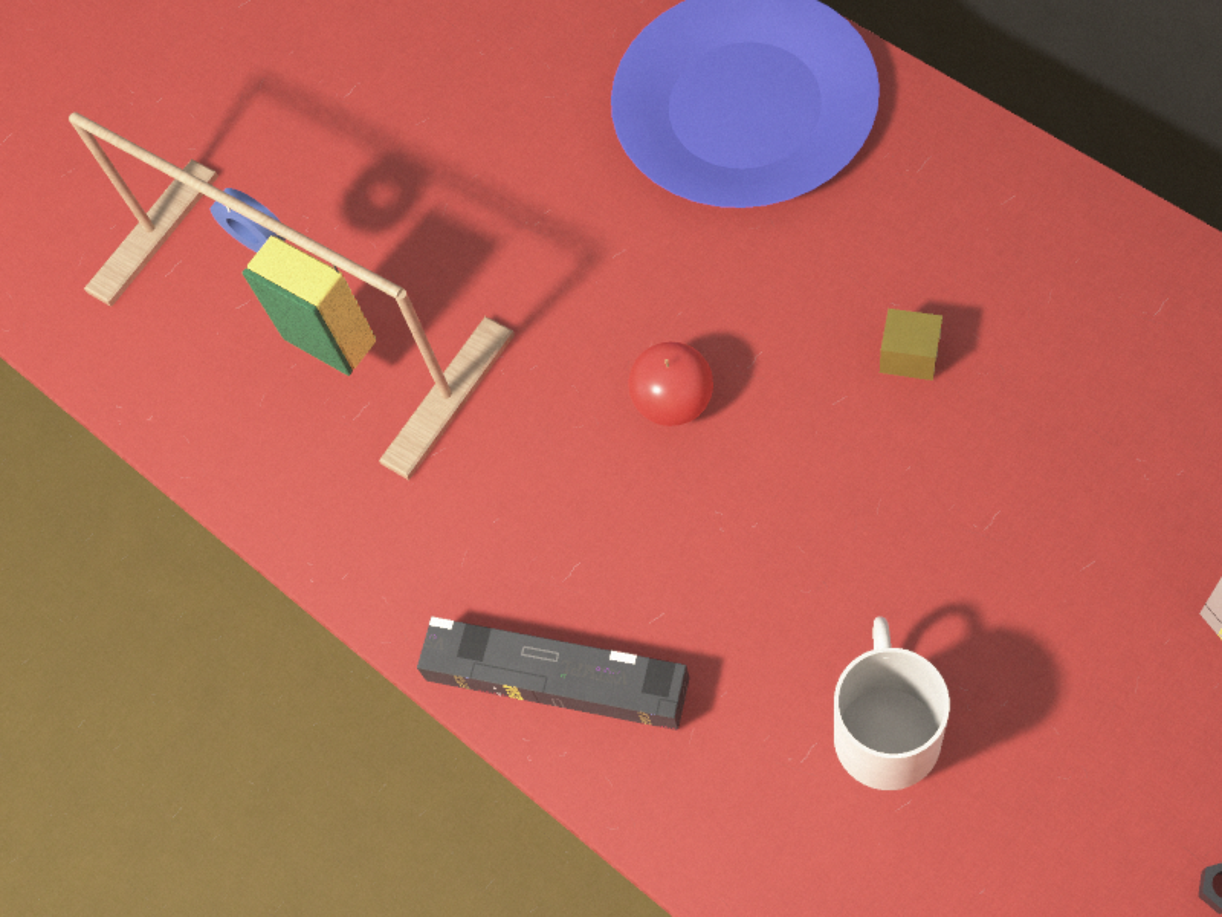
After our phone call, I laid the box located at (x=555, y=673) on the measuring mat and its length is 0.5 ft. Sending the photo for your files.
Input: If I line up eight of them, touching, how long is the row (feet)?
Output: 4 ft.
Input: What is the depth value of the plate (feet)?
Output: About 3.7 ft.
